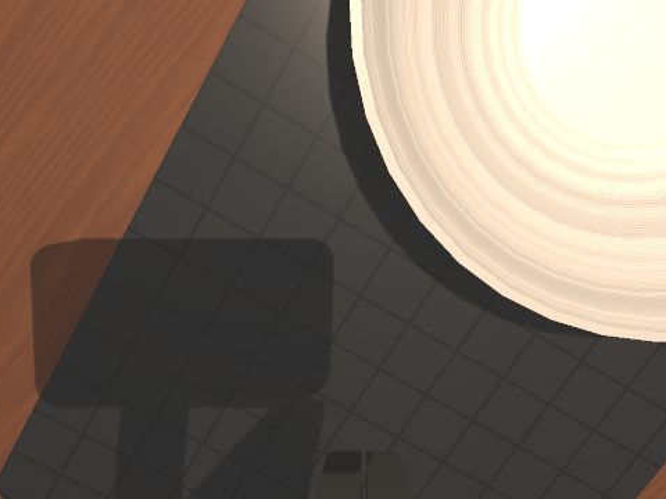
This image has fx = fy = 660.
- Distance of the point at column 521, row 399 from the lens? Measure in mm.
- Around 252 mm
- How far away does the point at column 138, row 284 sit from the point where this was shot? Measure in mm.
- Around 250 mm
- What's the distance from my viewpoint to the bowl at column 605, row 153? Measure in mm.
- Around 221 mm
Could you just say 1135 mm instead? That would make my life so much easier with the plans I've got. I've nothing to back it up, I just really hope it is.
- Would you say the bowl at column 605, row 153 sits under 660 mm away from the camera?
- Yes
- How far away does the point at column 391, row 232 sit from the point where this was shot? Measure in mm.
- Around 238 mm
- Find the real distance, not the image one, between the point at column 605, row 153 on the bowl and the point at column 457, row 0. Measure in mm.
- Around 73 mm
